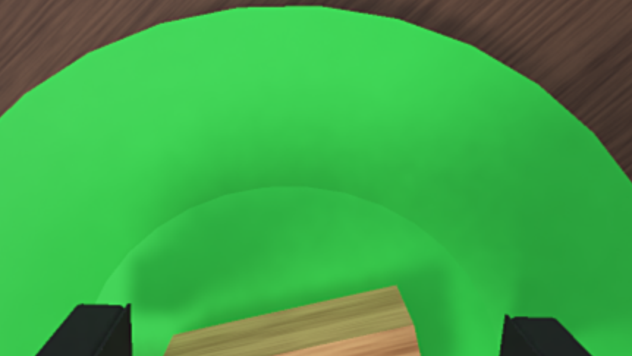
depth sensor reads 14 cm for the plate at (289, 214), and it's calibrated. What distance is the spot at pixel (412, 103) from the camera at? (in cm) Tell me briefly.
12.7 cm.
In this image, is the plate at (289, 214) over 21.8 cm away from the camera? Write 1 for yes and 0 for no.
0
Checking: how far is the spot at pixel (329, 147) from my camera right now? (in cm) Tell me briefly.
It's 13.3 cm away.
